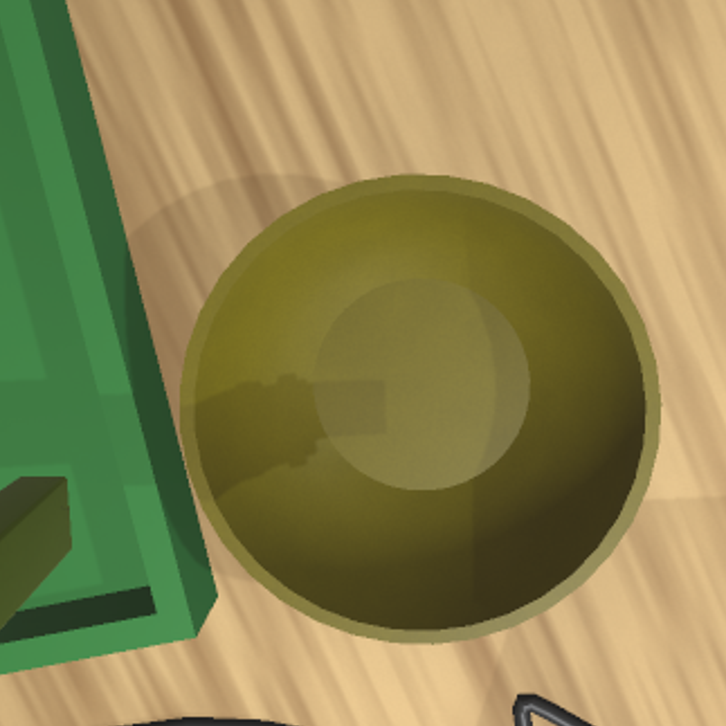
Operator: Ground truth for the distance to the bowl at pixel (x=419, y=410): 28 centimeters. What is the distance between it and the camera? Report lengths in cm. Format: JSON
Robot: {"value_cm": 28}
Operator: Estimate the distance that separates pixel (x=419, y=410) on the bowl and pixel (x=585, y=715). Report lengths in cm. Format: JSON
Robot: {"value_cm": 11}
